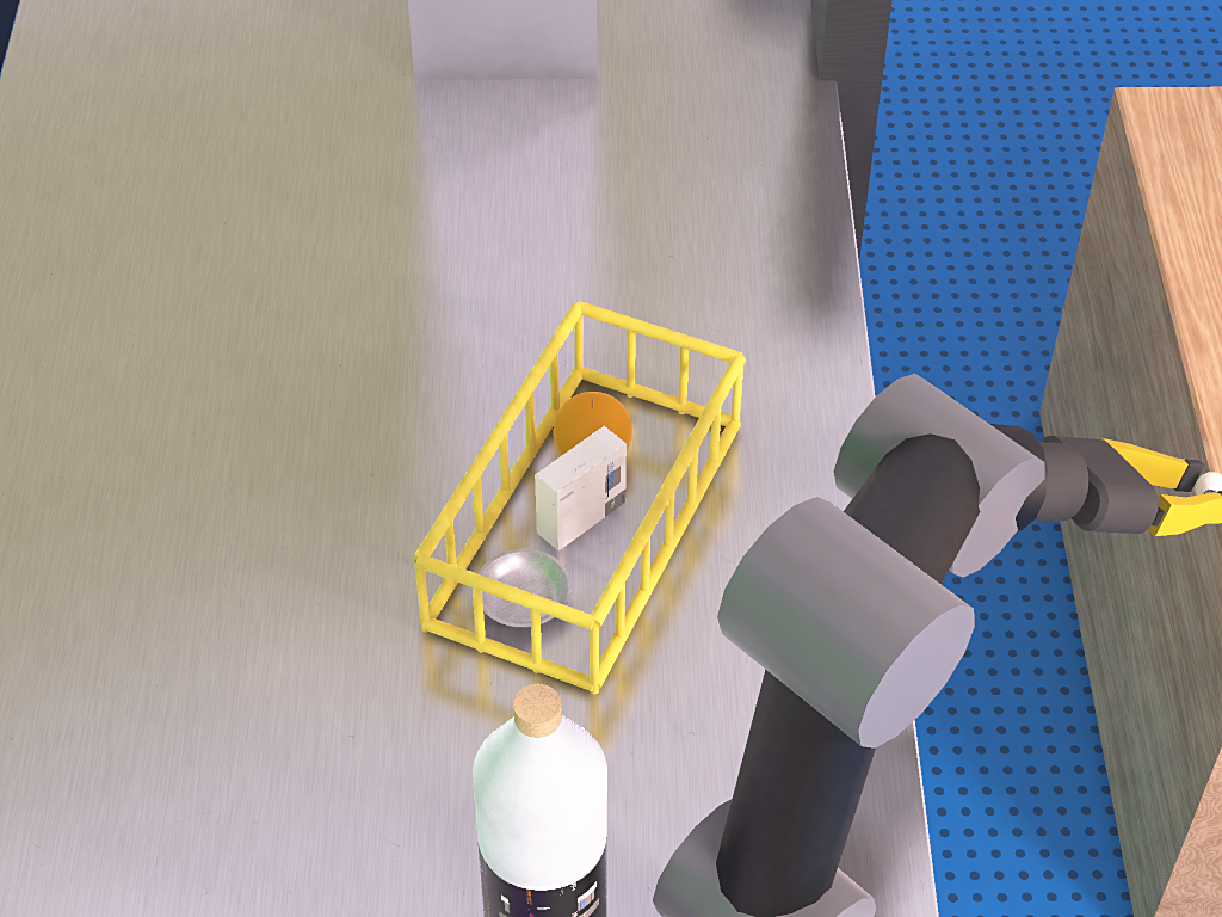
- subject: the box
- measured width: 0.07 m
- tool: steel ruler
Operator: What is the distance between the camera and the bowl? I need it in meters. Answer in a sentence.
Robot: The camera is 1.38 m from the bowl.
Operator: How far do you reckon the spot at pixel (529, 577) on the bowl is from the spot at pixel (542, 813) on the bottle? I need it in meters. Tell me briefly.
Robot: Straight line: 0.34 m.
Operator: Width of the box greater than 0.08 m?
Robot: No.
